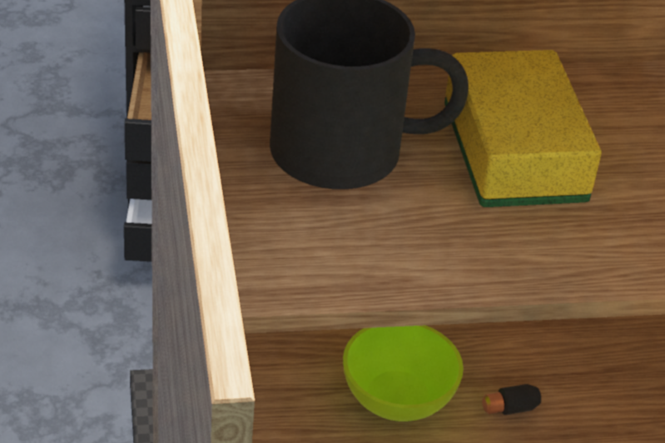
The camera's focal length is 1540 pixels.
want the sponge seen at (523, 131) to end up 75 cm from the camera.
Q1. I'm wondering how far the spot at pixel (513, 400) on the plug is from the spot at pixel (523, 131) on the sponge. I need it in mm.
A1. They're about 246 mm apart.

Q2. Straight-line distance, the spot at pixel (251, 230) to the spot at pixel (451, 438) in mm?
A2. Around 270 mm.

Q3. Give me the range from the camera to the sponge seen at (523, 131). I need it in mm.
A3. The depth is 927 mm.

